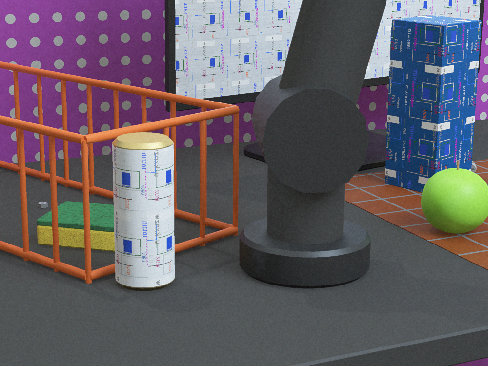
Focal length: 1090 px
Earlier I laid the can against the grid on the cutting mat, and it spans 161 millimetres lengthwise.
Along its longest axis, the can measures 161 millimetres.
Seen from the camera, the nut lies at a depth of 1390 millimetres.
